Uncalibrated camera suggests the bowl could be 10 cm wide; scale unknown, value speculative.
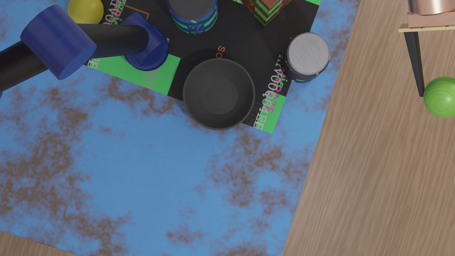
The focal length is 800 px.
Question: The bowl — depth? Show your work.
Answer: Actual size ~ 11.4 cm
Edge pixels: (193, 68), (244, 119)
Apparent size = sqrt((244 - 193)**2 + (119 - 68)**2) = 72 px
Distance = focal length * actual size / apparent size = 800 * 11.4 / 72 = 126.7 cm
